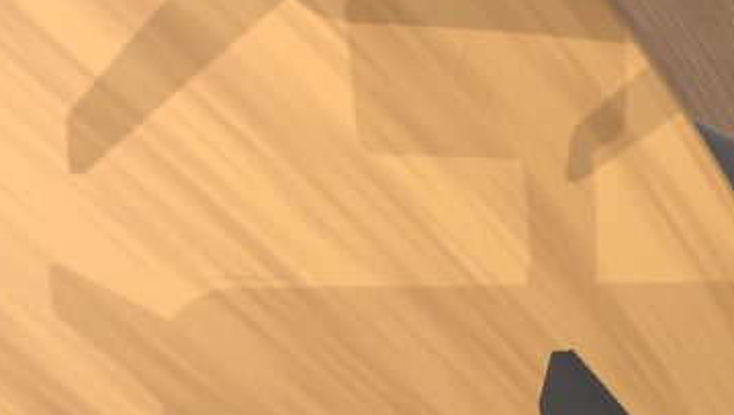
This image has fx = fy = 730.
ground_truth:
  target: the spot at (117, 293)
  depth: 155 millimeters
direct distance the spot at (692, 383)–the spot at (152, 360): 150 millimeters
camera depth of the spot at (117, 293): 155 millimeters
